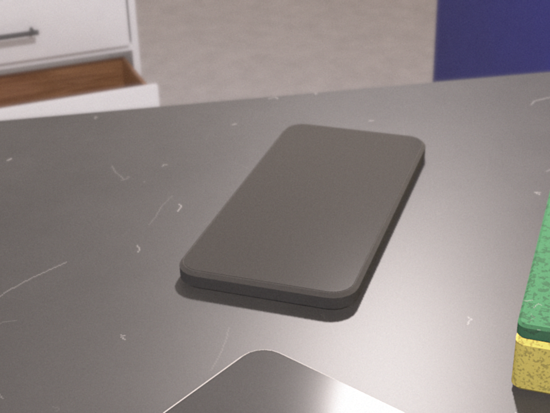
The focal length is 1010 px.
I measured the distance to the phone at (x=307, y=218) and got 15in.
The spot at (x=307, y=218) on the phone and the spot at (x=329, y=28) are 97.7in apart.
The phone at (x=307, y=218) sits 15in from the camera.
